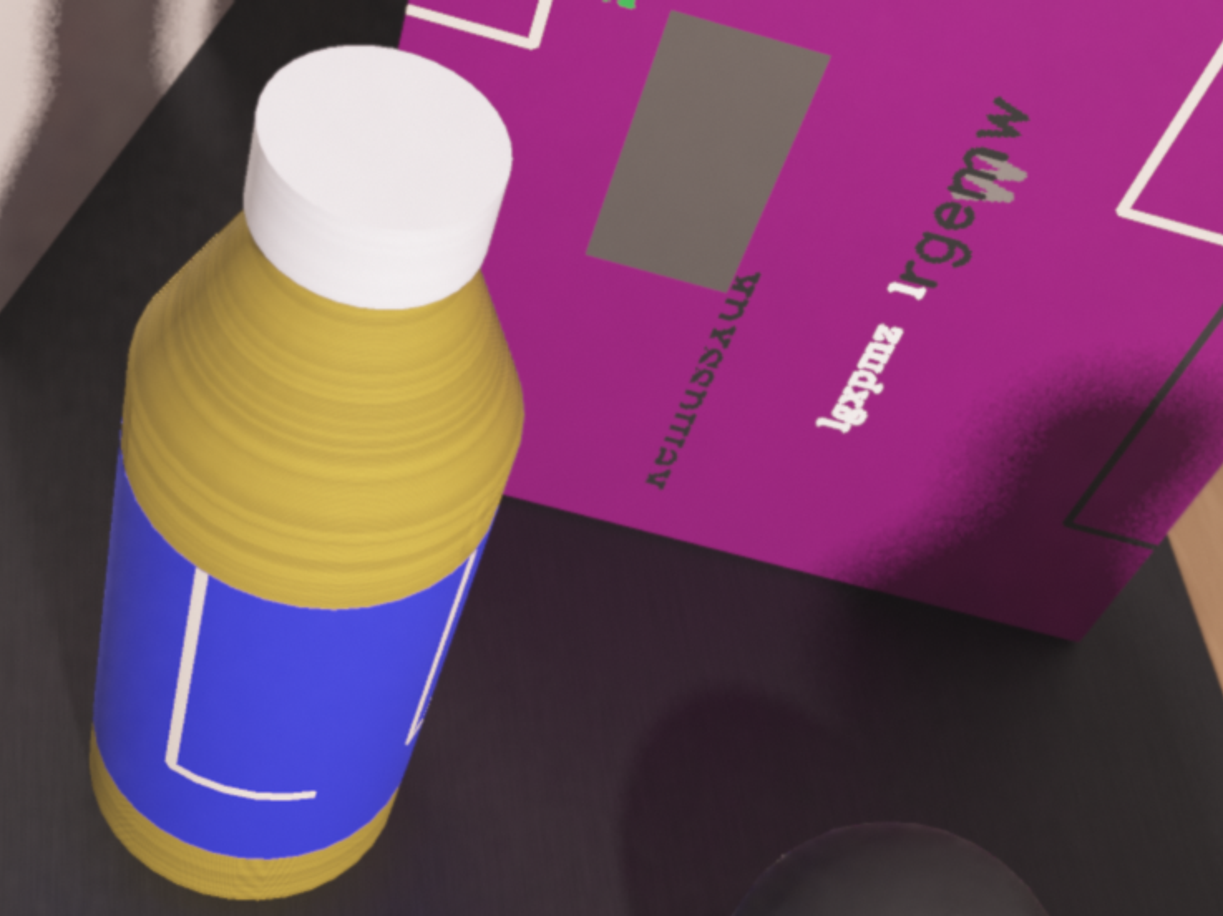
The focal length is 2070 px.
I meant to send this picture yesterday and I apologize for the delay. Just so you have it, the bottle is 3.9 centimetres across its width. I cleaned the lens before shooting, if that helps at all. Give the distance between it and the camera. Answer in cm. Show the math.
Real size ≈ 3.9 cm (given)
Edge pixels: (118, 452), (501, 494)
Apparent size = √((501 − 118)² + (494 − 452)²) = 385 px
Depth = focal length × real size / apparent size = 2070 × 3.9 / 385 = 21.0 cm
